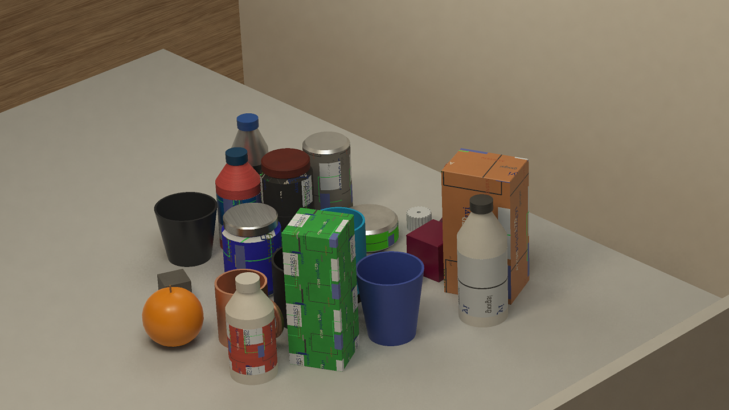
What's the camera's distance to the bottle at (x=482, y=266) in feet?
9.8 feet
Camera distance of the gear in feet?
10.7 feet
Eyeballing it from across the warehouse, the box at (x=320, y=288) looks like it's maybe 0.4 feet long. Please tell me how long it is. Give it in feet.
0.7 feet
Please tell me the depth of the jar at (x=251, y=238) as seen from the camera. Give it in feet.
10.1 feet
